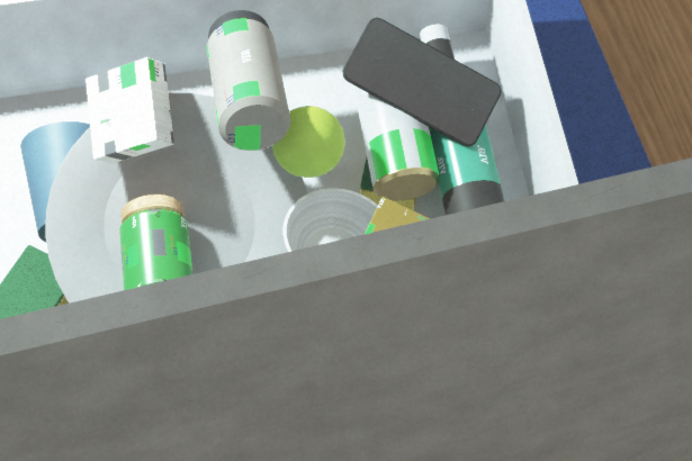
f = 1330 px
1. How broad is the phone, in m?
0.07 metres
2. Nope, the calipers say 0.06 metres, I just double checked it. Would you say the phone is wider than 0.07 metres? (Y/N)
N
